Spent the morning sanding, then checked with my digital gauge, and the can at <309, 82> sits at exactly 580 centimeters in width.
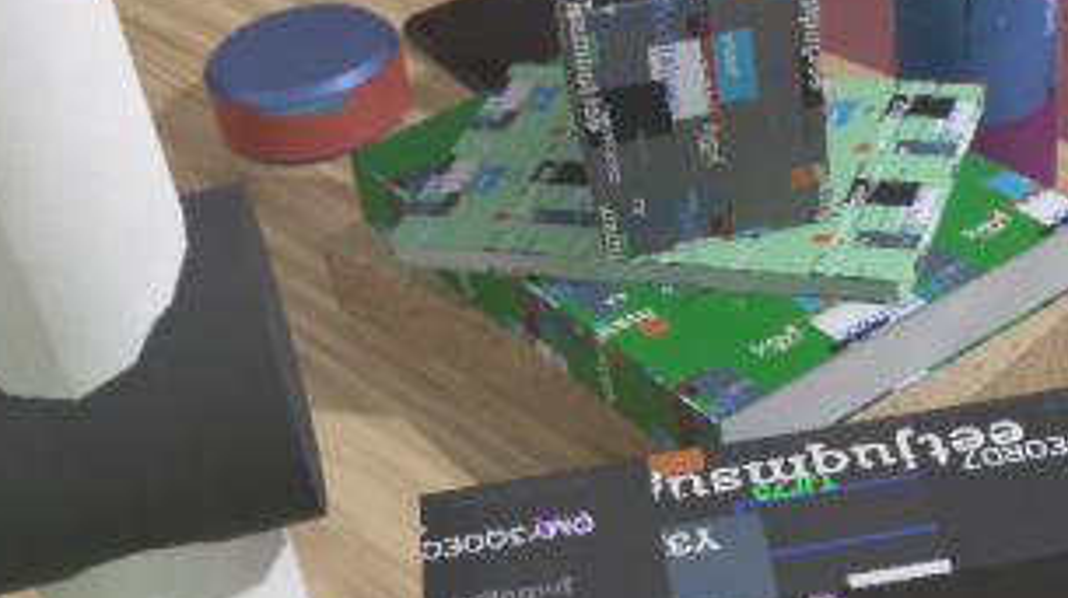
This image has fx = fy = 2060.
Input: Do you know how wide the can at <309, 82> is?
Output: Roughly 8.2 centimeters. The 580 centimeters figure must have the wrong number or unit.
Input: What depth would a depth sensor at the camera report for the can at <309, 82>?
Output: Around 85 centimeters.
